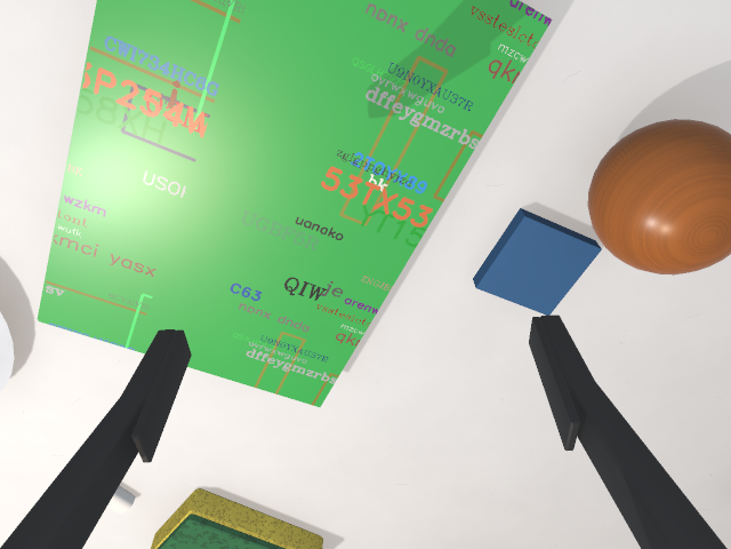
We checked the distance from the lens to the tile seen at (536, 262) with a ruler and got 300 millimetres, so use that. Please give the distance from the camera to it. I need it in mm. The distance from the camera to the tile seen at (536, 262) is 300 millimetres.
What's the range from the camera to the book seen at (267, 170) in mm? Measured from the camera, the book seen at (267, 170) is 250 millimetres away.
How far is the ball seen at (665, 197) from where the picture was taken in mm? In camera coordinates, the ball seen at (665, 197) has a depth of 223 millimetres.
